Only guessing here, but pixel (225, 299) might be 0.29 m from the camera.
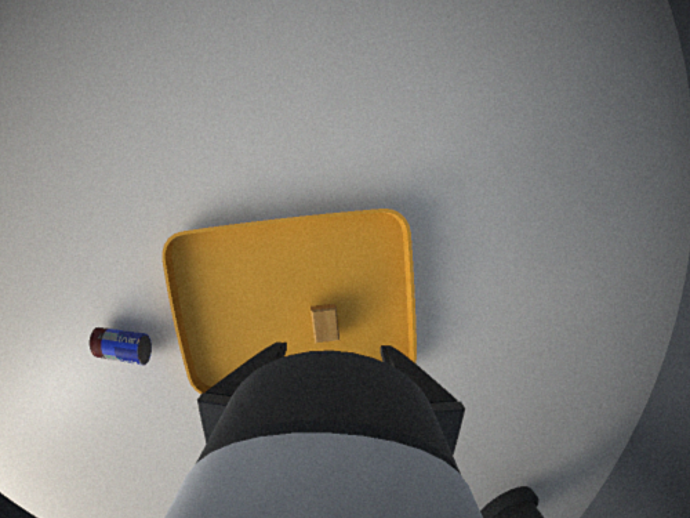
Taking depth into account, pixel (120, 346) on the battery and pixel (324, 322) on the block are 0.162 m apart.
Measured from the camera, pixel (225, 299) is 0.227 m away.
